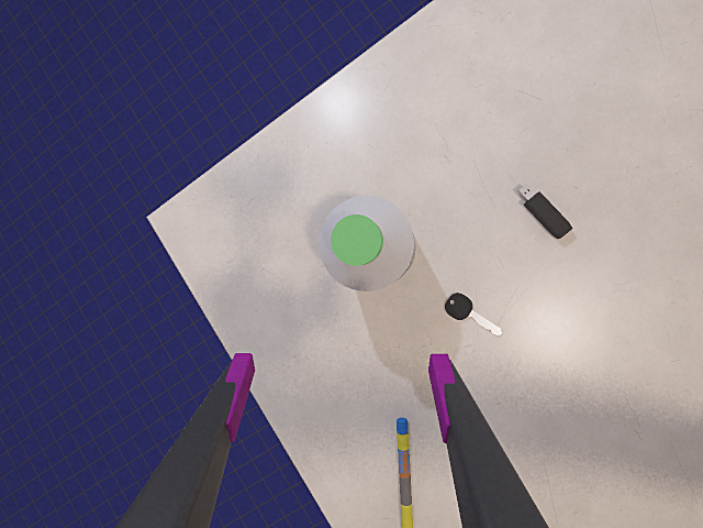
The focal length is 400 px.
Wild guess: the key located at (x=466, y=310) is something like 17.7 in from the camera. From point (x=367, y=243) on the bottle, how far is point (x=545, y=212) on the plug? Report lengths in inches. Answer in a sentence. I get 7.2 in.
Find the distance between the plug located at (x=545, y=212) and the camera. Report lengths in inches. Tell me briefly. Estimated at 13 in.
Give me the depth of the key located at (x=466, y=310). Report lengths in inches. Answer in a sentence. I'd say 13.7 in.
